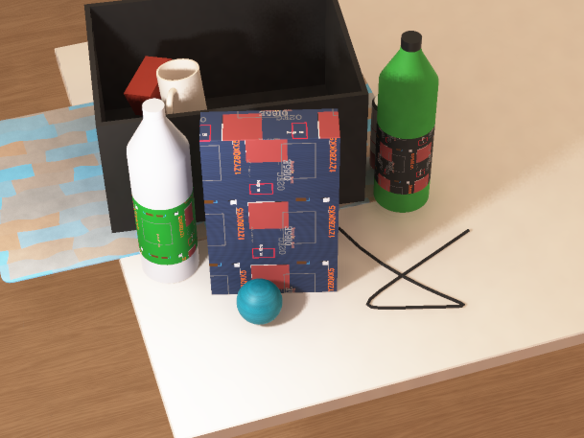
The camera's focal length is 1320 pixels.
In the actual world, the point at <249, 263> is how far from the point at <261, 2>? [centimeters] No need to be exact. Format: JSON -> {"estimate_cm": 48}
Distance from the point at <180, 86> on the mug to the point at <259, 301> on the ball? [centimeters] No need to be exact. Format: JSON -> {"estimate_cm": 36}
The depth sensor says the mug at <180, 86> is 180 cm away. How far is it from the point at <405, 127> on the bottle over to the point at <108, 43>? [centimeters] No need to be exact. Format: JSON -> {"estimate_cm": 48}
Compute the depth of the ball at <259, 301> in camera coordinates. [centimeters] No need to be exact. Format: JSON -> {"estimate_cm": 170}
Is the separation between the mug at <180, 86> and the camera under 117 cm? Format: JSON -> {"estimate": false}
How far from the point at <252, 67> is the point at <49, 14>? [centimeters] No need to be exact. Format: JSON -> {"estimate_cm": 158}
